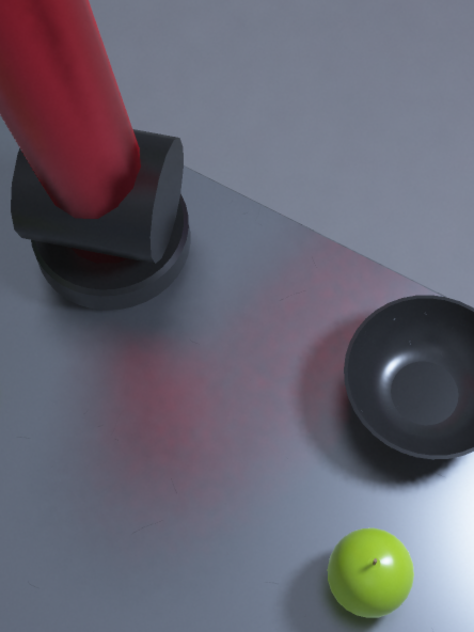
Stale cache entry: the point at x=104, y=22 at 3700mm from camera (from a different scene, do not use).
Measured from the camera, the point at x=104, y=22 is 1989mm away.
